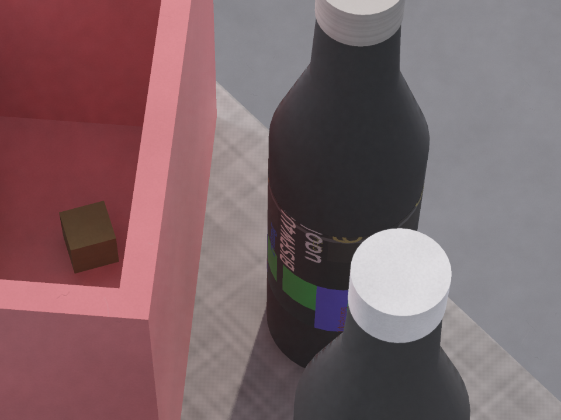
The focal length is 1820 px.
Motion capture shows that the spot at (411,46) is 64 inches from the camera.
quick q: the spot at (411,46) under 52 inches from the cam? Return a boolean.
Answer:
false
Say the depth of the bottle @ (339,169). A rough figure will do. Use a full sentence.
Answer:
The distance from the camera to the bottle @ (339,169) is 22 inches.
